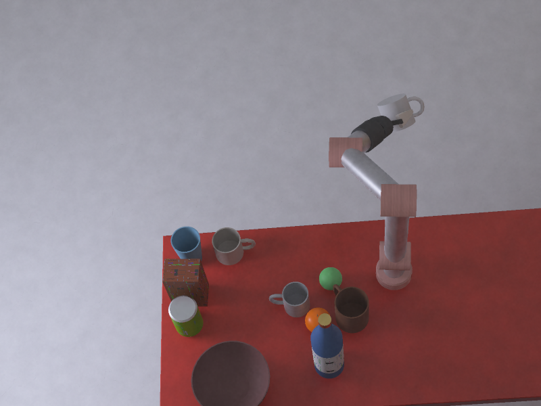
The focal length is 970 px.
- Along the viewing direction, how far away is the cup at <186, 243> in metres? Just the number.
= 2.63
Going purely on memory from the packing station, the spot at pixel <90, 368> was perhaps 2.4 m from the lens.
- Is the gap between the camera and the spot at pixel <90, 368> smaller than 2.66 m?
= nope
